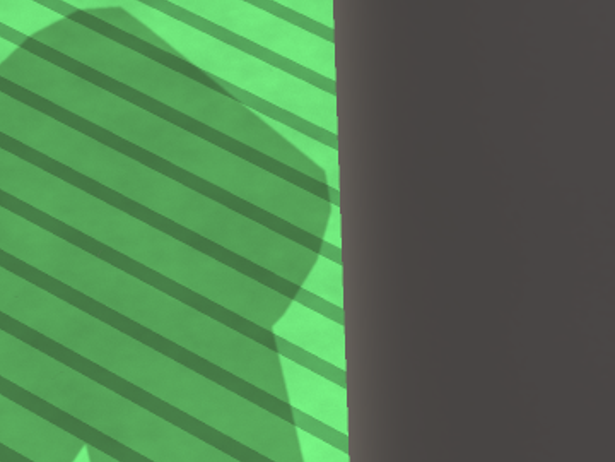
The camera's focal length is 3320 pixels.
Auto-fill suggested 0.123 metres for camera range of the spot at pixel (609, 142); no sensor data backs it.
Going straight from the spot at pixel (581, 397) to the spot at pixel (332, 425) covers 1.768 metres.
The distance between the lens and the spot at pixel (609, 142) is 0.243 metres.
